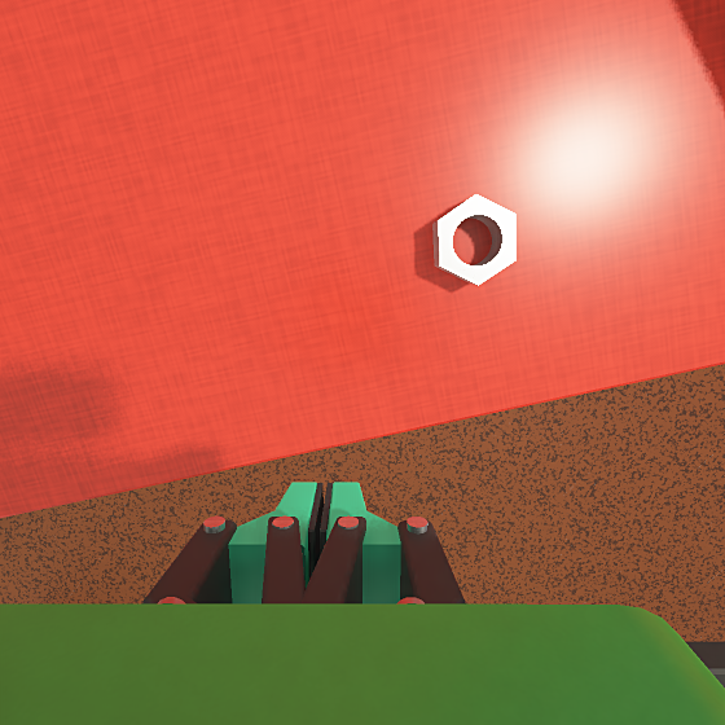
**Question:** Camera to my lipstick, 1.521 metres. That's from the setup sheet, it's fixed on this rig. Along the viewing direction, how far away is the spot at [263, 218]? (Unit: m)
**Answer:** About 0.25 metres.

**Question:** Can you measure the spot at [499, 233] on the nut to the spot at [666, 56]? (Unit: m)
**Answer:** About 0.12 metres.

